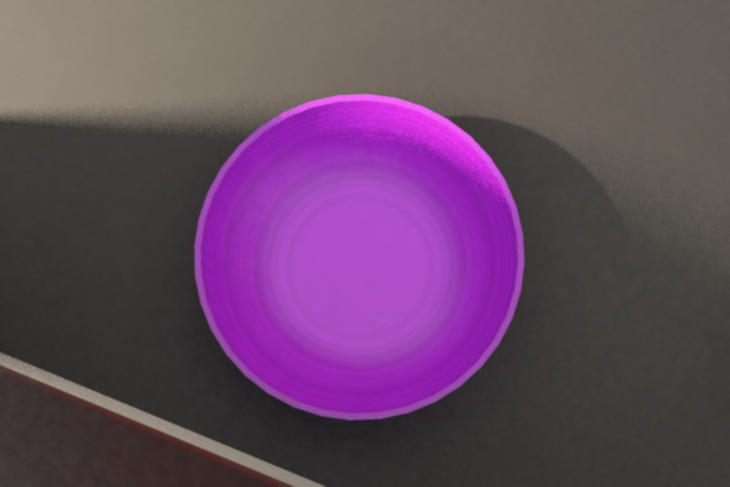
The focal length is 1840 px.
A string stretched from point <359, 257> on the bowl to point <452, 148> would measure 0.074 meters.
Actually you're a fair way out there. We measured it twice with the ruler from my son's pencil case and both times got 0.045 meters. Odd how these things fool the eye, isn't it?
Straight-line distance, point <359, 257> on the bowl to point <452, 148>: 0.045 meters.
